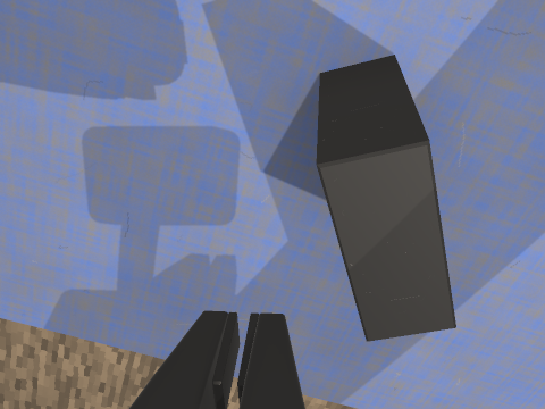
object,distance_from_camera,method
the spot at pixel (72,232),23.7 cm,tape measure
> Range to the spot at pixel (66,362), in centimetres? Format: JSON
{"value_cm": 173.6}
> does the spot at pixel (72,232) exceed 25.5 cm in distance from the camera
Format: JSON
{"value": false}
